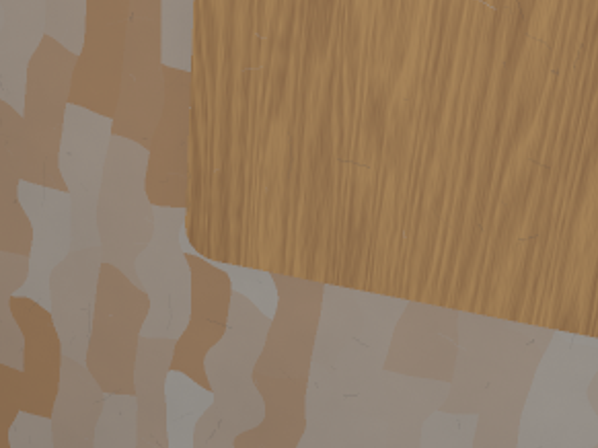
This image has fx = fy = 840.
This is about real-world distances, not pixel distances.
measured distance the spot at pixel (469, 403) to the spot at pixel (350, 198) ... 98 mm
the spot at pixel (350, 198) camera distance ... 319 mm
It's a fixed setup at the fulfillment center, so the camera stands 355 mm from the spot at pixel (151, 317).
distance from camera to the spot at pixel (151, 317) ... 355 mm
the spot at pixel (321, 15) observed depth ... 282 mm
